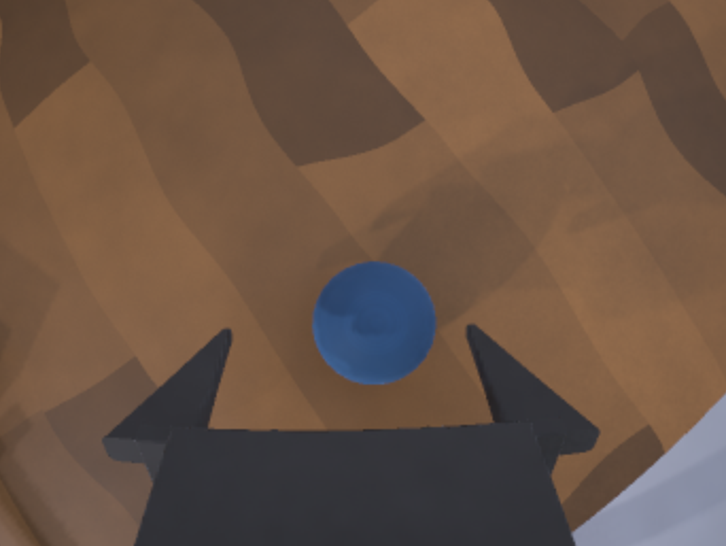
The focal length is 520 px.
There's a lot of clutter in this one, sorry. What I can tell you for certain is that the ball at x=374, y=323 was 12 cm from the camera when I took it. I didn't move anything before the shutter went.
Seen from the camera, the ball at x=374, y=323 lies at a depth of 12 cm.
